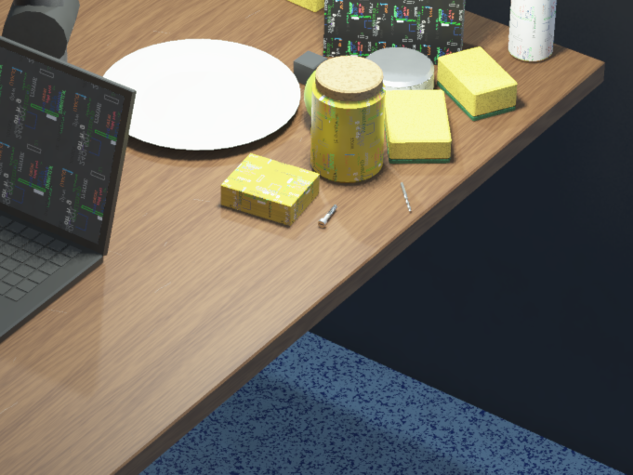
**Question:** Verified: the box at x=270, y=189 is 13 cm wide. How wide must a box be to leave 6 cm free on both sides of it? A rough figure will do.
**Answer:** 25 cm.

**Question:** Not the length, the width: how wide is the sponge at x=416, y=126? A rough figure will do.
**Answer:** 10 cm.

